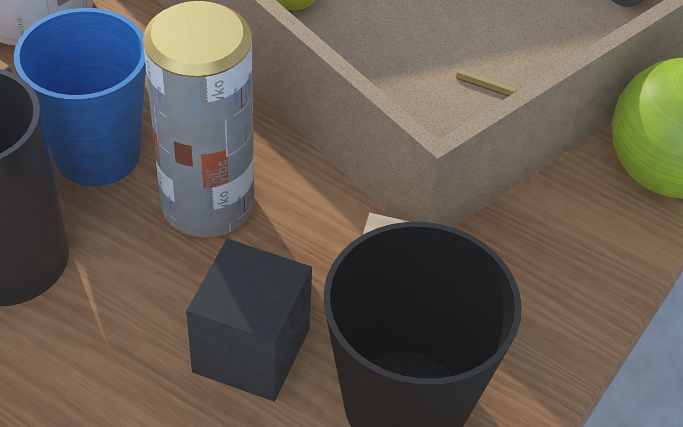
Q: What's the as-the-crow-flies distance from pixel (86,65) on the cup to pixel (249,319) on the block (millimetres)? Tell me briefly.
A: Around 207 mm, point to point.
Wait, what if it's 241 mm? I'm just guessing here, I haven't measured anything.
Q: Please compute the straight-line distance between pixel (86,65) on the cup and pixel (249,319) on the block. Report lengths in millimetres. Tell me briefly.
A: They're about 207 mm apart.
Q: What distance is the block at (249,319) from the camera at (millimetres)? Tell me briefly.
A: Somewhere near 596 mm.
